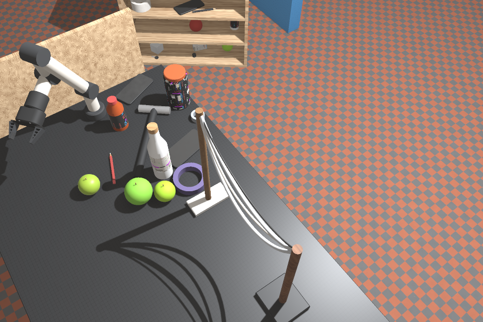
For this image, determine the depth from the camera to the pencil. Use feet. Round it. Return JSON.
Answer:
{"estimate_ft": 5}
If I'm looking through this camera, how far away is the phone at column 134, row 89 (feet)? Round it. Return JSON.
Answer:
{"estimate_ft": 5}
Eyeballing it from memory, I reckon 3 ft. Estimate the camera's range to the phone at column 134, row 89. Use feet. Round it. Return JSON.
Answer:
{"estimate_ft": 5}
